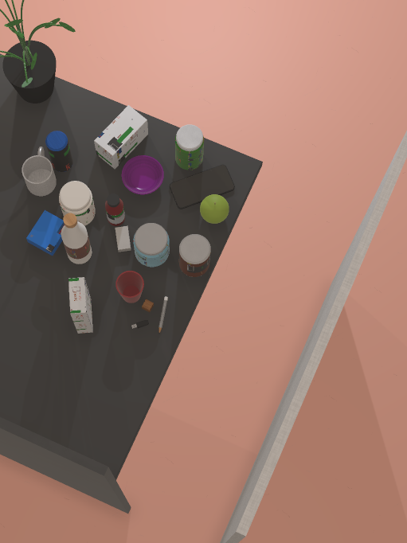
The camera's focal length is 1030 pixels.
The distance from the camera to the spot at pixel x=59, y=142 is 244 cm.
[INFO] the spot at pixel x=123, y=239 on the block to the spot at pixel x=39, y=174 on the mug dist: 27 cm
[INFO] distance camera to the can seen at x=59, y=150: 244 cm
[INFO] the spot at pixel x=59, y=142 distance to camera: 244 cm
